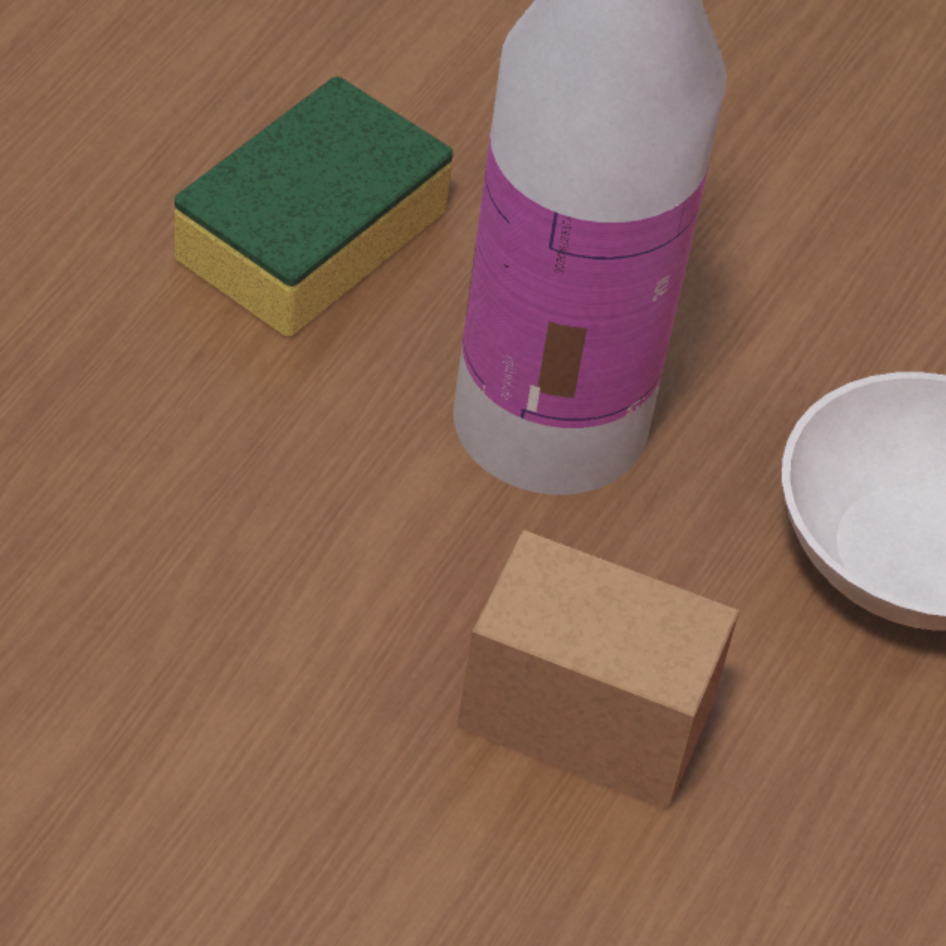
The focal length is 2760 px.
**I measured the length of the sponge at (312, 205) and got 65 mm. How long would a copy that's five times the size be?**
325 mm

